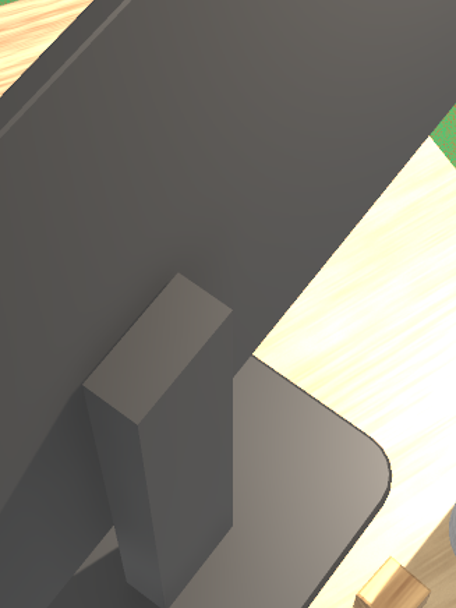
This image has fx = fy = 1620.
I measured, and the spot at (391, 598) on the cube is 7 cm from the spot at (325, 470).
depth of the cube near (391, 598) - 71 cm
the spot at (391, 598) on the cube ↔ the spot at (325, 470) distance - 7 cm
